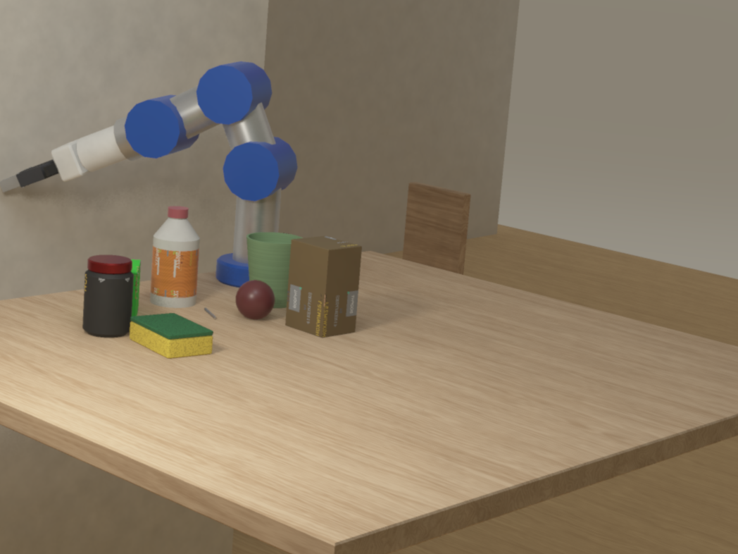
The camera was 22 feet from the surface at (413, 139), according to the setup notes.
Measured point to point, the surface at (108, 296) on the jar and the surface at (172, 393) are 0.8 feet apart.
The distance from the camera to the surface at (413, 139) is 22 feet.
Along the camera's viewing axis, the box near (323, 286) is 7.3 feet out.
